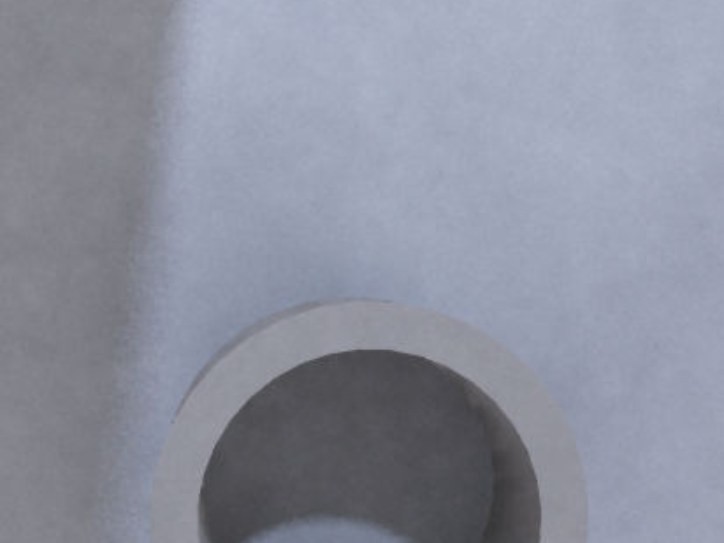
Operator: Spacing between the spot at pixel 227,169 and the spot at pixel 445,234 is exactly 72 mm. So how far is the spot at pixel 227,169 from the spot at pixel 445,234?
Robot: 72 mm
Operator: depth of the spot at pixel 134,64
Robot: about 377 mm
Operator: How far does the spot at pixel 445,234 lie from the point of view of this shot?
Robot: about 387 mm
